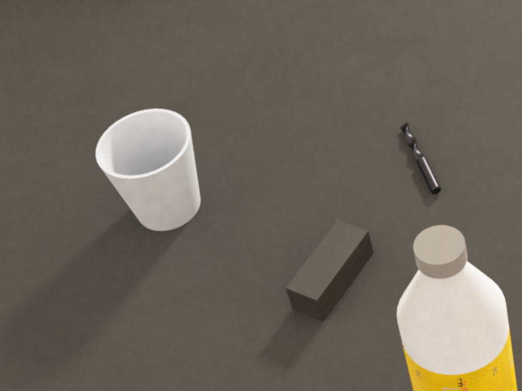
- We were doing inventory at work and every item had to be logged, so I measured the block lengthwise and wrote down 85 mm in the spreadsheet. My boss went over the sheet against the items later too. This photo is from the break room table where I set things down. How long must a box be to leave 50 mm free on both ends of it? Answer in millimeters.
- 185 mm
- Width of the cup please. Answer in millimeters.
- Roughly 77 mm
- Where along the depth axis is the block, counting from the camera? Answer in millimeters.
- Roughly 981 mm
